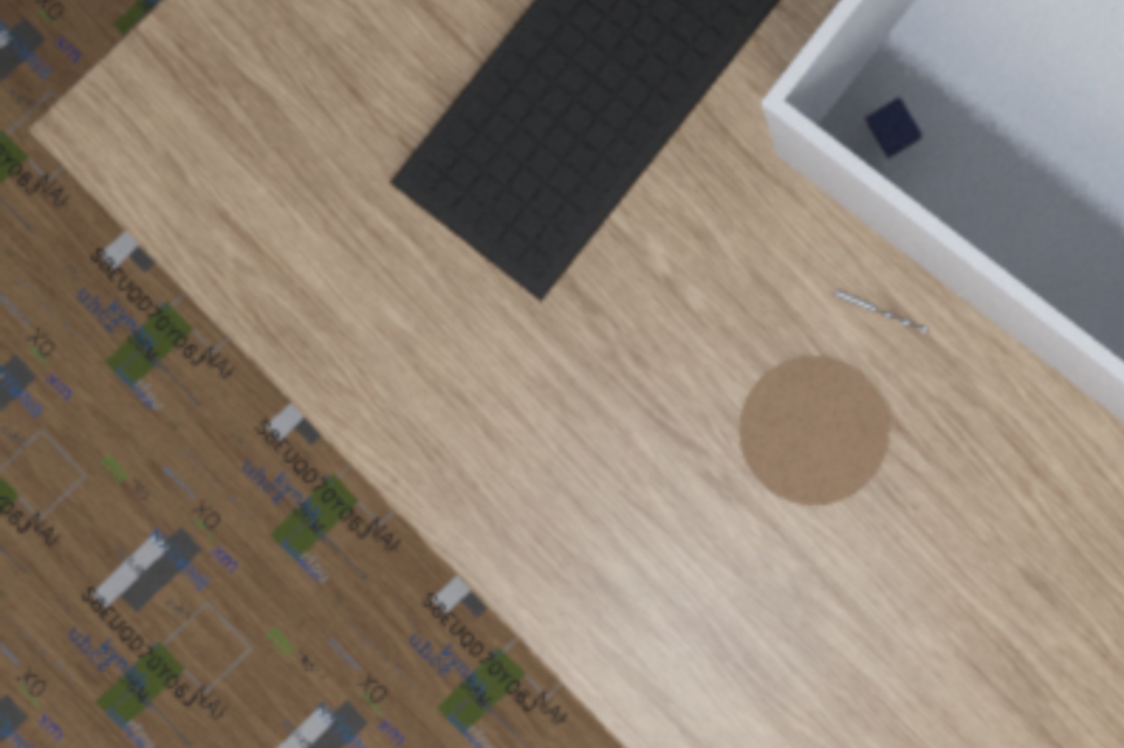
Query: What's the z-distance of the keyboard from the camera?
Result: 8.7 ft.
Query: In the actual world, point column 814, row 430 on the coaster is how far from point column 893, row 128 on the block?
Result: 0.7 ft.
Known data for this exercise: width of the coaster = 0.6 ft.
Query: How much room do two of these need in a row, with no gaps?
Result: 1.2 ft.
